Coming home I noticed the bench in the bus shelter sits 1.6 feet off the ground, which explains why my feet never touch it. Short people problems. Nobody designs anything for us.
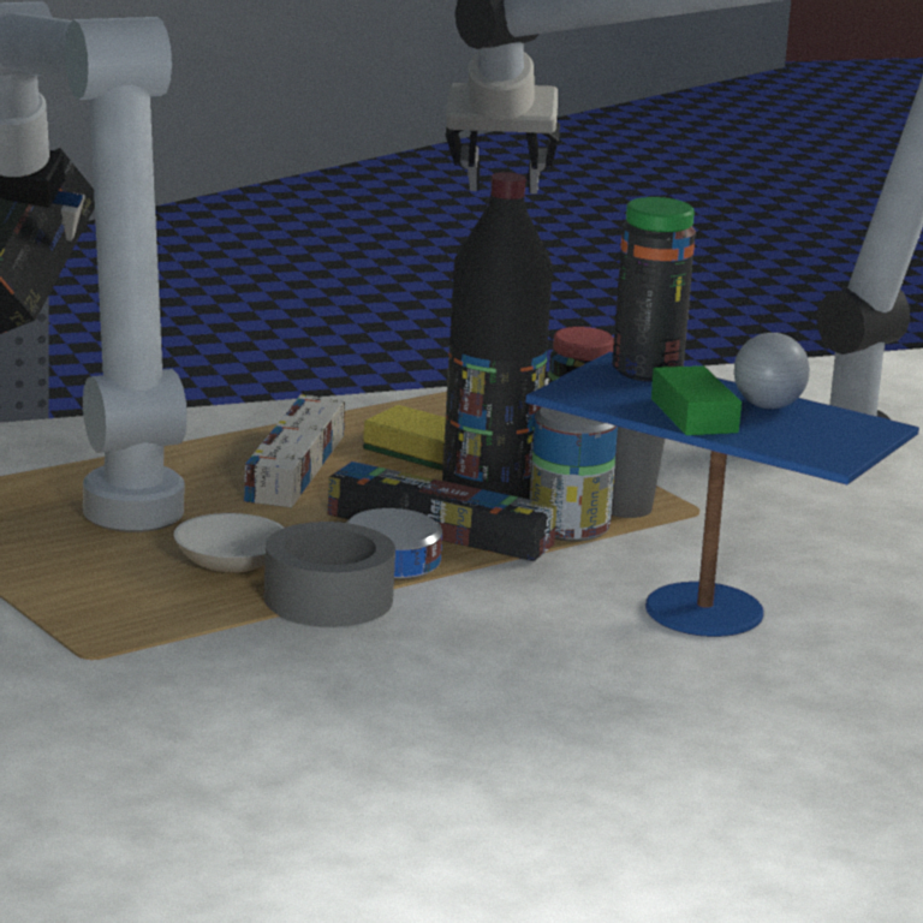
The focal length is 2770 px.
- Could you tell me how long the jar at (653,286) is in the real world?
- 0.5 feet.
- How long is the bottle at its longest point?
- 0.9 feet.
